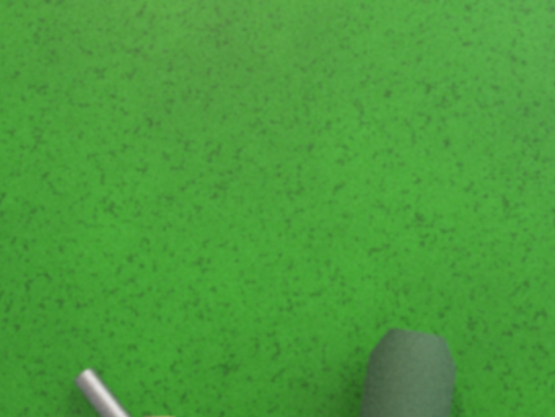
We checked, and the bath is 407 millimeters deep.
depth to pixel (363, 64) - 175 millimeters.
